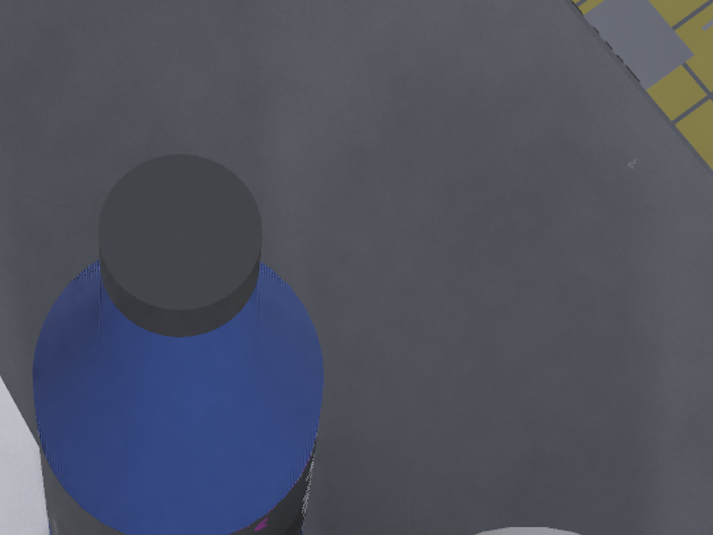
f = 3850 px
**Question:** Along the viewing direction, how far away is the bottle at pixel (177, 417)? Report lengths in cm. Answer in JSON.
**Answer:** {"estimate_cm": 75.3}

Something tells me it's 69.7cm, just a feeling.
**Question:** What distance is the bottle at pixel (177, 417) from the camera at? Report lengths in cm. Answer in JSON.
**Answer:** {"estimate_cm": 75.3}

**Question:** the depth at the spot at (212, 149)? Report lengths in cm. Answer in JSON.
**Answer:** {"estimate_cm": 95.3}

